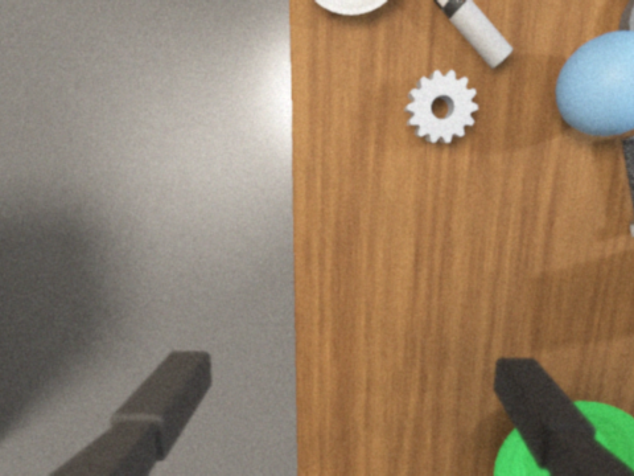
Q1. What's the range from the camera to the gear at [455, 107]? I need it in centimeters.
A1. Approx. 28.6 cm

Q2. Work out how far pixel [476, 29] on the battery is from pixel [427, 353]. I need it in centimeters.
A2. Approx. 26.2 cm

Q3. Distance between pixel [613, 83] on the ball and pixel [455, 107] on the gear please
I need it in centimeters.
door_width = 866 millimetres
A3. Approx. 9.6 cm

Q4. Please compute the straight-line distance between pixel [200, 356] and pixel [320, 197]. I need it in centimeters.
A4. Approx. 25 cm

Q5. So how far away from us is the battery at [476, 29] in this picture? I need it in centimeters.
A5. Approx. 27.7 cm

